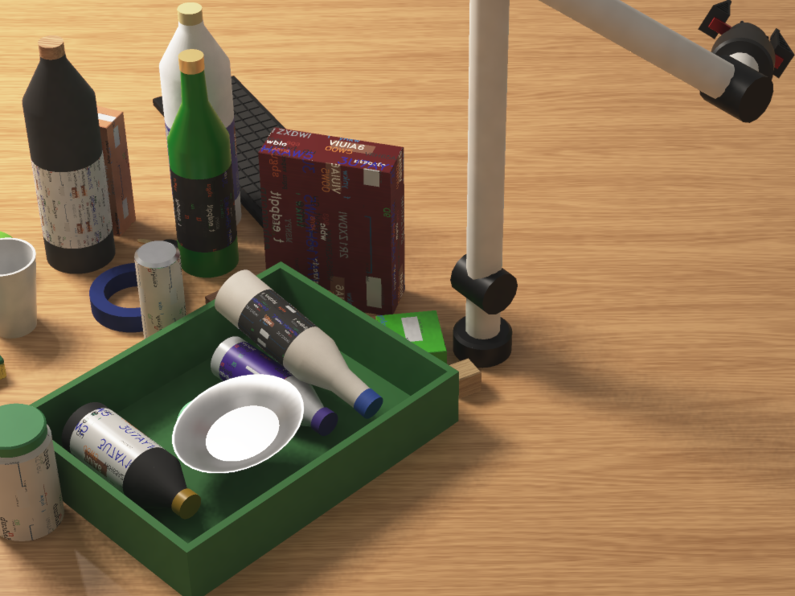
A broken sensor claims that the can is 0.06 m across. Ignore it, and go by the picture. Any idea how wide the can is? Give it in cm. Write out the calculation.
Depth ≈ 218.1 cm
Edges: (138, 291), (183, 285)
Size in the image = √((183 − 138)² + (291 − 285)²) = 45 px
Focal length ≈ 1850 px
True size = depth × size in the image ÷ focal length = 218.1 × 45 ÷ 1850 = 5.3 cm
